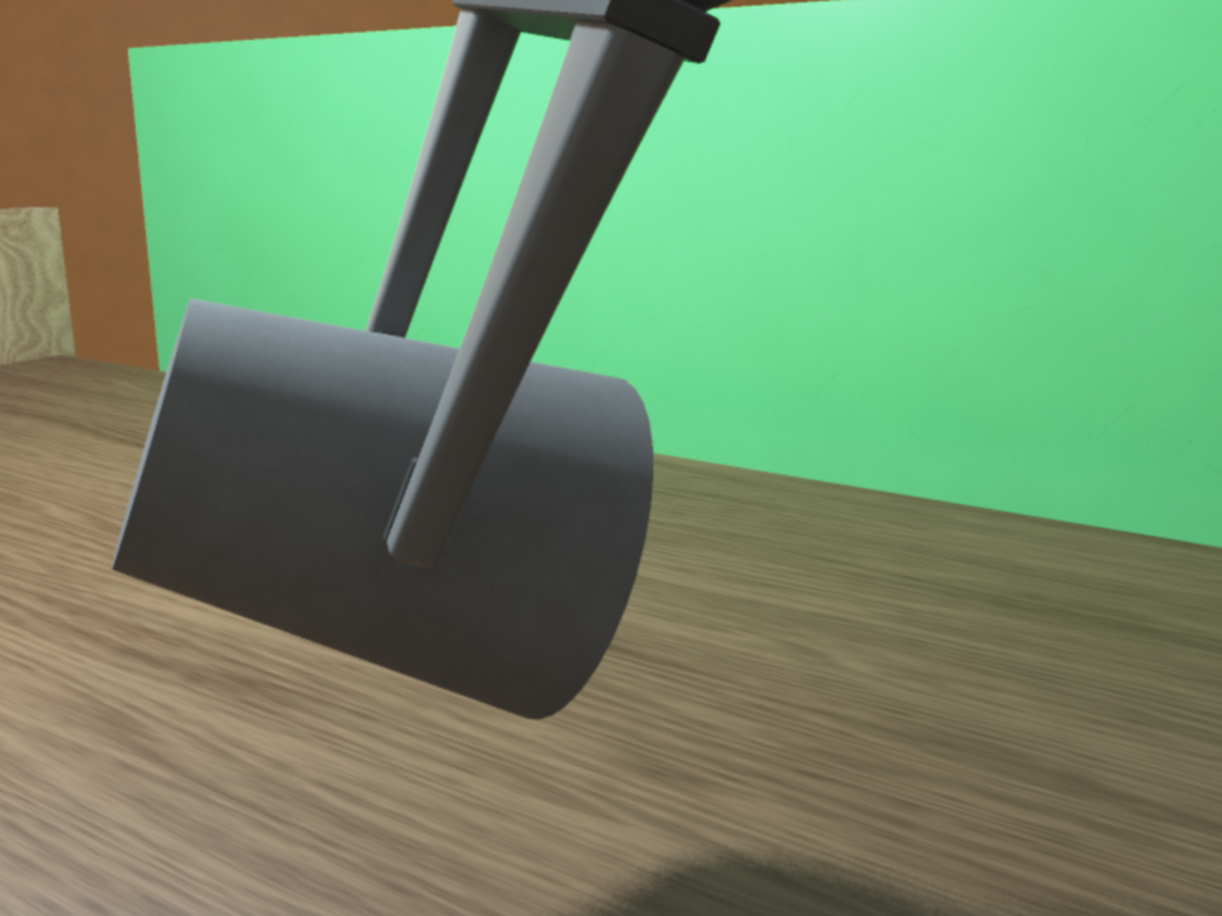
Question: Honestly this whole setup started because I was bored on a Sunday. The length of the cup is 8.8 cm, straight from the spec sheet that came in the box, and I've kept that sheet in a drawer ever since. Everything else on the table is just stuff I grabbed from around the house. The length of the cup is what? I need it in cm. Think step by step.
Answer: True size ≈ 8.8 cm, as given
So the length is 8.8 cm.
